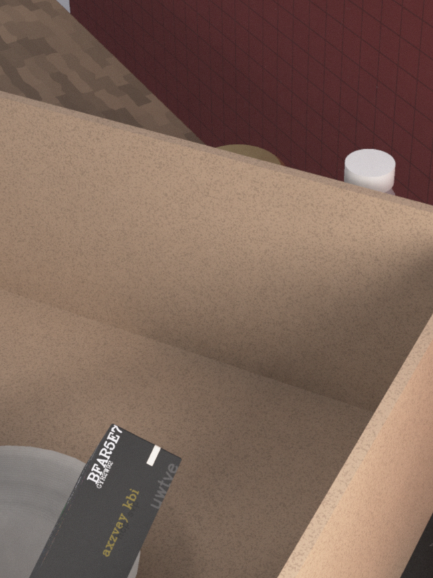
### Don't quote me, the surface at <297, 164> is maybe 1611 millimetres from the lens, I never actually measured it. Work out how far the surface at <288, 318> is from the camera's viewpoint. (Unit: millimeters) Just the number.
856

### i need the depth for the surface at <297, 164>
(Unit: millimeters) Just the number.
1383

